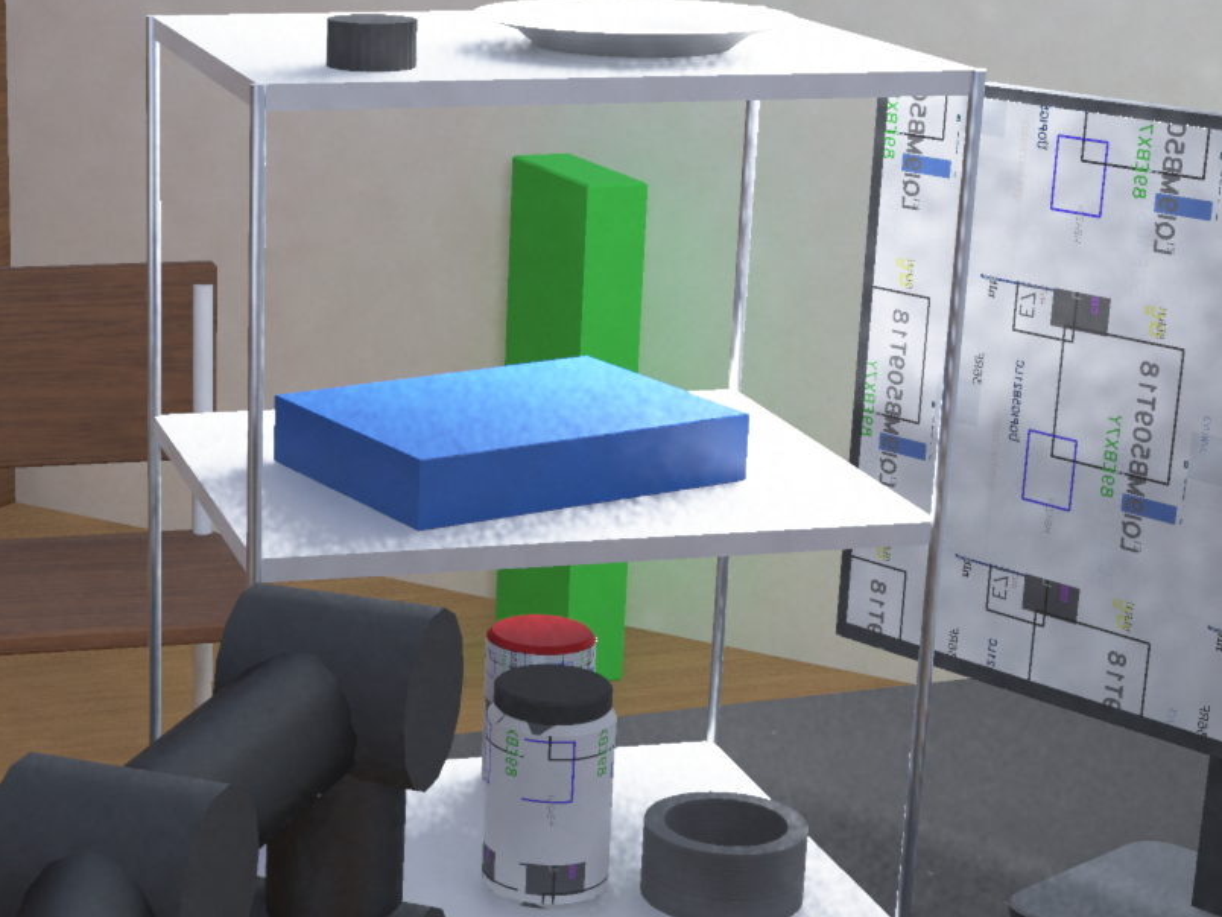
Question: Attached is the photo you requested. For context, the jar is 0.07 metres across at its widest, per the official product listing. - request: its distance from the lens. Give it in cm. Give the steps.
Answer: Actual span ≈ 7.0 cm (given)
Edges: (485, 784), (611, 789)
Span in the image = √((611 - 485)² + (789 - 784)²) = 126 px
Focal length ≈ 2740 px
Depth = focal length × actual span / span in the image = 2740 × 7.0 / 126 = 152.2 cm
